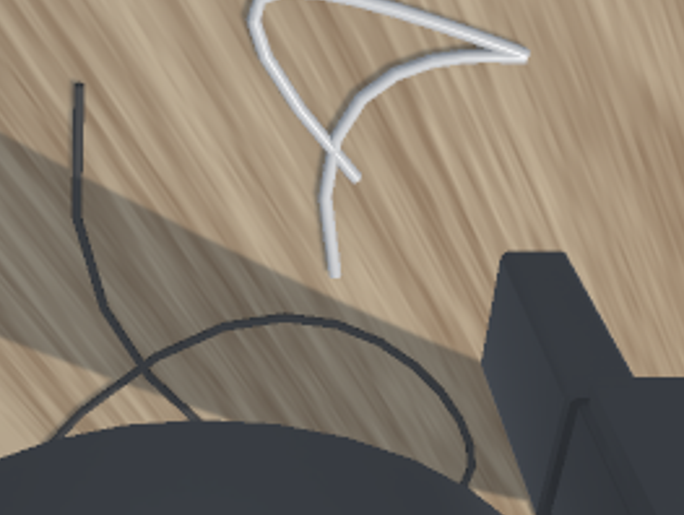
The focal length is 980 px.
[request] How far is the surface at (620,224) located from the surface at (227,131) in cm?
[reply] 12.5
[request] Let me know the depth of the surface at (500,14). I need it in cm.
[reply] 26.9
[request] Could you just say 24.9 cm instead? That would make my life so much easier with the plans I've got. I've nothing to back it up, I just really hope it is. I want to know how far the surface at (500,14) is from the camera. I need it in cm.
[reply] 26.9
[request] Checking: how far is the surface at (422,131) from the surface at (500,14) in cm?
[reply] 3.9
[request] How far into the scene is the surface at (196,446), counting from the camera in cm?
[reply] 7.6
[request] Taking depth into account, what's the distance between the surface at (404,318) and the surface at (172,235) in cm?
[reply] 8.2
